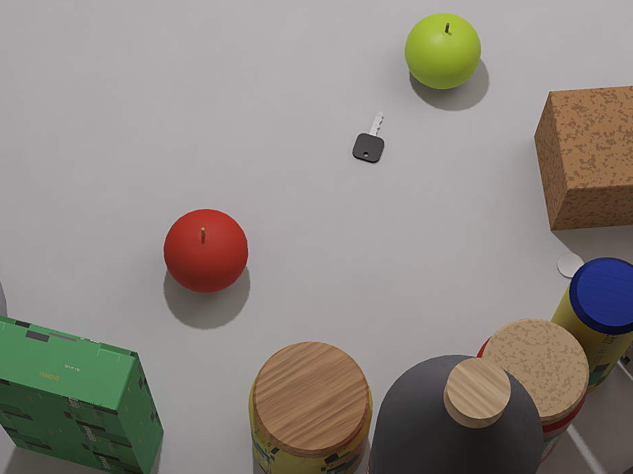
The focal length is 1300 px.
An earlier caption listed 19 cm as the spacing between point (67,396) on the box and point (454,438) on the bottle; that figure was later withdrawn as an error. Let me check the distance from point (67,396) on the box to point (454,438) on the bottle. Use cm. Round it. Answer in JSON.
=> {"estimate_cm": 24}
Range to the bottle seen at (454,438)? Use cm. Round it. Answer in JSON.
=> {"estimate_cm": 63}
